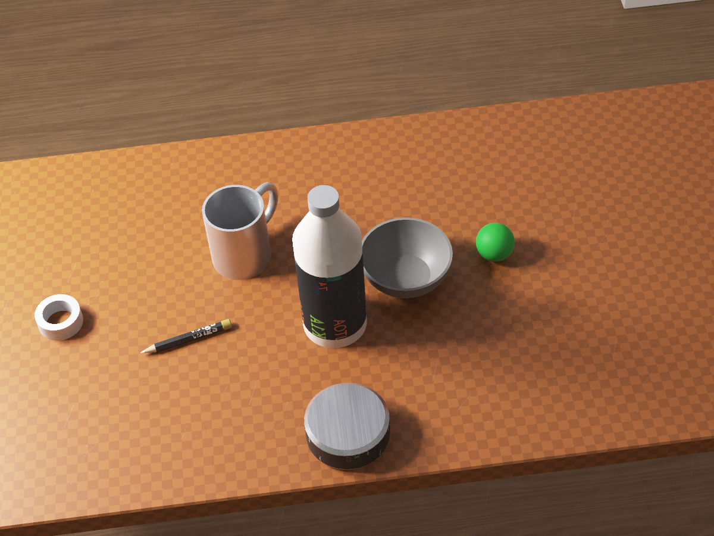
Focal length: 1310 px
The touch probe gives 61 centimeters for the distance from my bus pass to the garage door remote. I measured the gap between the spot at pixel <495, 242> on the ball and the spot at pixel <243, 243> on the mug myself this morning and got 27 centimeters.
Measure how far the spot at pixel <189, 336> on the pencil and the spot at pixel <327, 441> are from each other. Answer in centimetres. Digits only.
21

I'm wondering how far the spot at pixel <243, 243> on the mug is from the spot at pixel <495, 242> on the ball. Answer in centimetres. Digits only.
27

